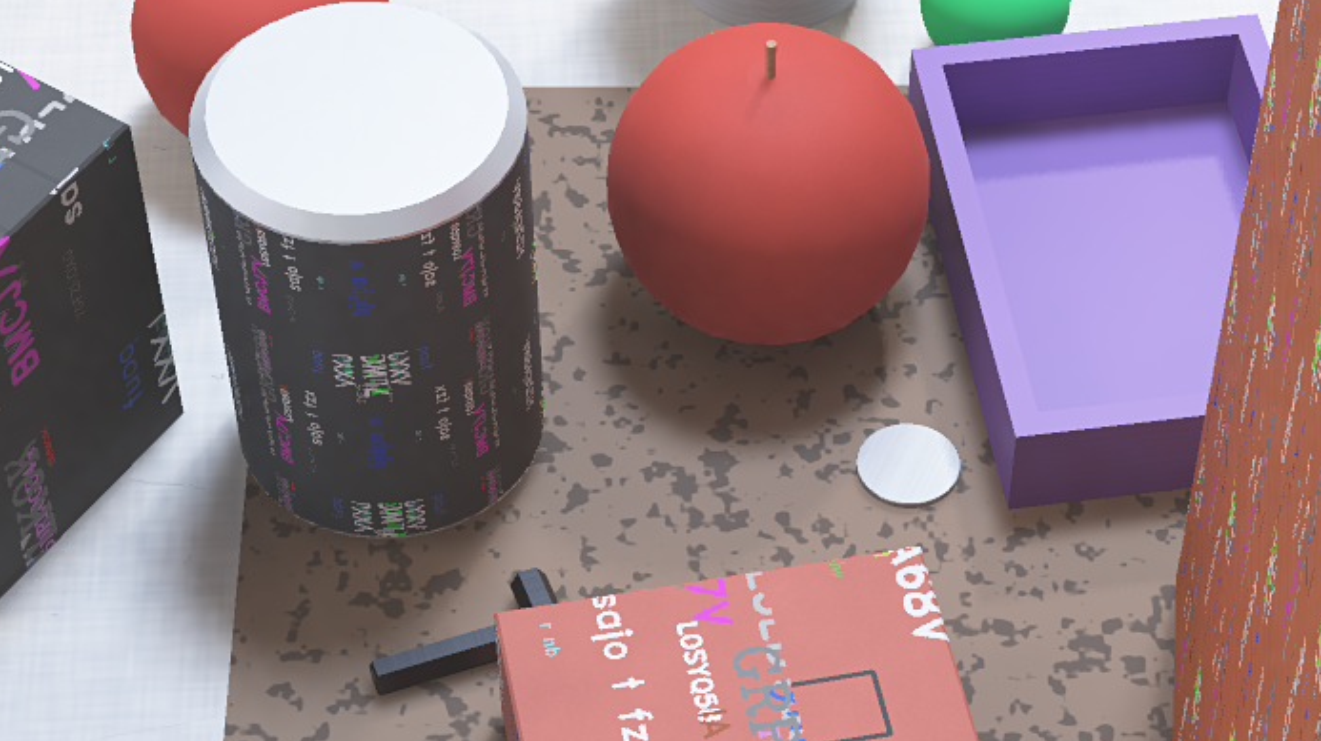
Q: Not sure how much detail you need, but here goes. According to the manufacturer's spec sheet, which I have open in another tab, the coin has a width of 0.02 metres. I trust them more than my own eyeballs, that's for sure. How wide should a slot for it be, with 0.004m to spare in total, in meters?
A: 0.024m
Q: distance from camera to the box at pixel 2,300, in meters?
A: 0.595m
